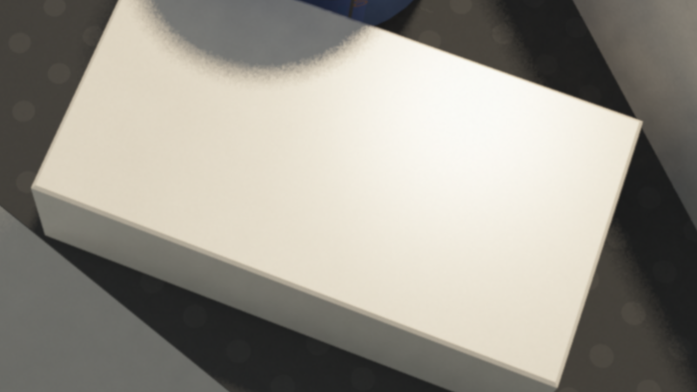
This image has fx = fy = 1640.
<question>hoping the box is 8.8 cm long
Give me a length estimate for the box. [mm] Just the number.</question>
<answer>118</answer>
